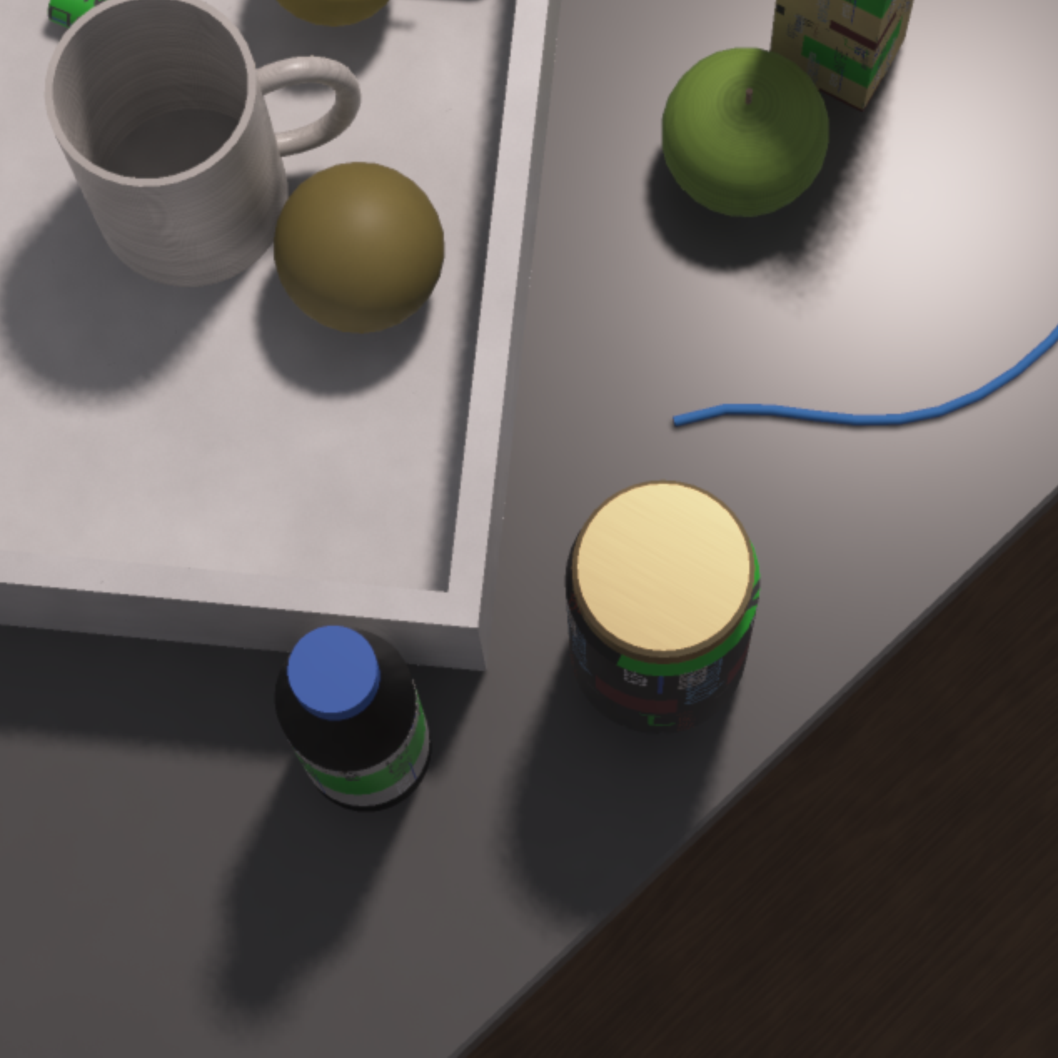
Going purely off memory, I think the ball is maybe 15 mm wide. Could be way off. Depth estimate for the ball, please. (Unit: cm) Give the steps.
Actual size ≈ 6.5 cm
Endpoints: (274, 247), (443, 247)
Apparent size = 443 - 274 = 169 px
Focal length ≈ 2930 px
Depth = focal length * actual size / apparent size = 2930 * 6.5 / 169 = 112.7 cm
